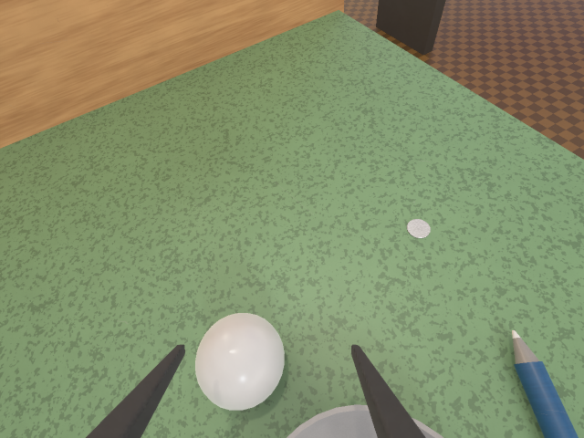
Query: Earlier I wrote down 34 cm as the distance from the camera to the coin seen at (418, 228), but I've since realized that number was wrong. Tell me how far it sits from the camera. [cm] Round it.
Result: Roughly 30 cm
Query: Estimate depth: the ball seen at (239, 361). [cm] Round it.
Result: Roughly 19 cm
